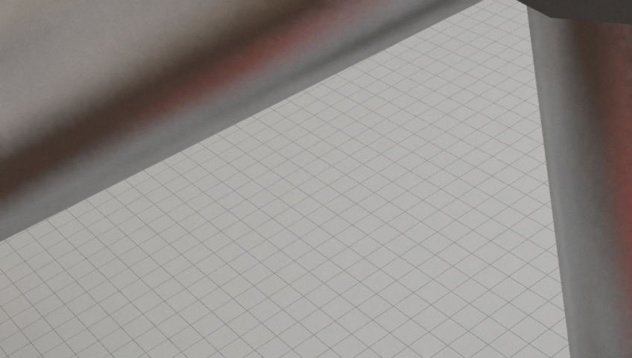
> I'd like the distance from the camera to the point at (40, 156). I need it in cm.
34.6
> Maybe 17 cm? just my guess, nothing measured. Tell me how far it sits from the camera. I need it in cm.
34.6
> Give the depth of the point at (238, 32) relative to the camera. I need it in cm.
31.3
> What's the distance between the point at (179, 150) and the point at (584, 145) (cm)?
12.7
